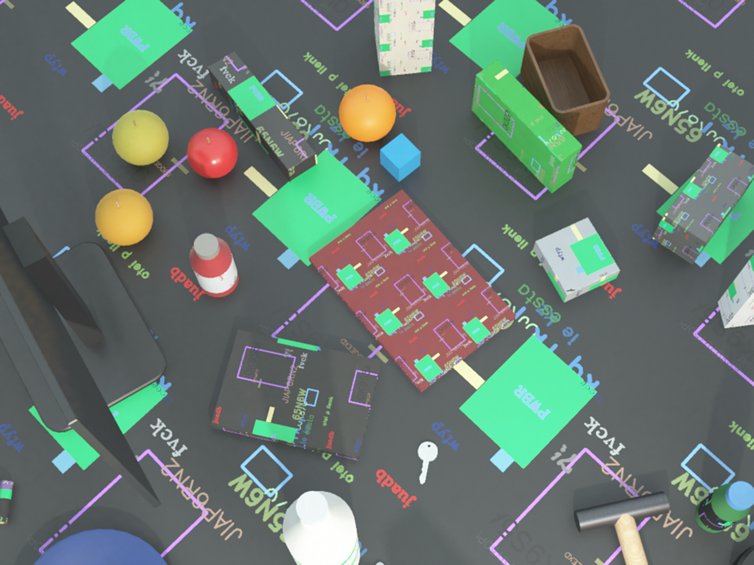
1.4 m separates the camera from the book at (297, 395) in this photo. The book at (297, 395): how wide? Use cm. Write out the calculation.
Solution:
Depth ≈ 140.0 cm (given)
Opposite edges: (284, 443), (306, 344)
Span in the image = √((306 − 284)² + (443 − 344)²) = 101 px
Focal length ≈ 1150 px
Physical span = depth × span in the image ÷ focal length = 140.0 × 101 ÷ 1150 = 12.3 cm
